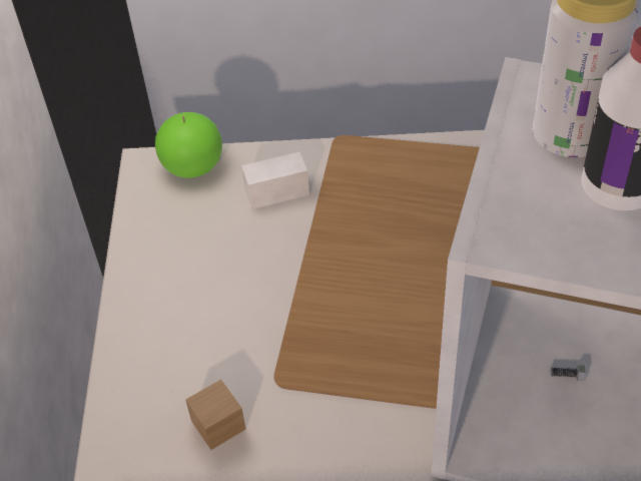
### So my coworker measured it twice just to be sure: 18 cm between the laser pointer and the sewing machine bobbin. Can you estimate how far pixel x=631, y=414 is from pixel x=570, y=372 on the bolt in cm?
Approx. 7.2 cm.

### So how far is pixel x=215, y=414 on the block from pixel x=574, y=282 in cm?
Approx. 42.6 cm.

